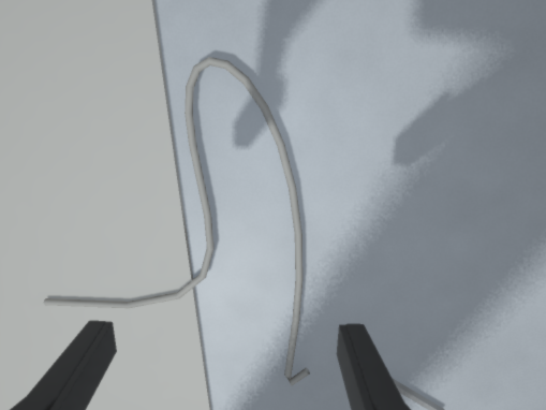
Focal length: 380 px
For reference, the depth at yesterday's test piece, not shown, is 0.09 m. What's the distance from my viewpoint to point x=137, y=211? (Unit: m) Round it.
0.19

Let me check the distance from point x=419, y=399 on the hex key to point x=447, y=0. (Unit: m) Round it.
0.18

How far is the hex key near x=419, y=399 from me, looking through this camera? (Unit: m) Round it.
0.19

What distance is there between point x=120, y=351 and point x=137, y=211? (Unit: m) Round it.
0.08

